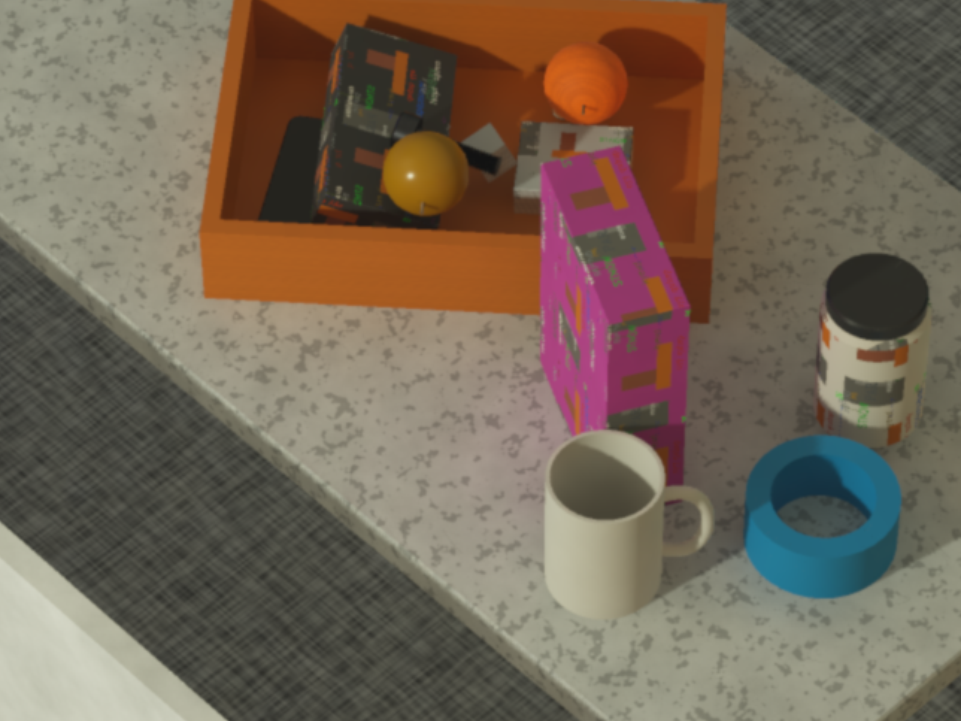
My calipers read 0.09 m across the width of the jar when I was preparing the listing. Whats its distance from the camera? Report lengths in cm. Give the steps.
Real size = 9.0 cm (as stated)
Edge pixels: (818, 344), (927, 354)
Size in pixels = sqrt((927 - 818)**2 + (354 - 344)**2) = 109 px
Focal length ~ 4890 px
Depth = focal length * real size / size in pixels = 4890 * 9.0 / 109 = 403.8 cm
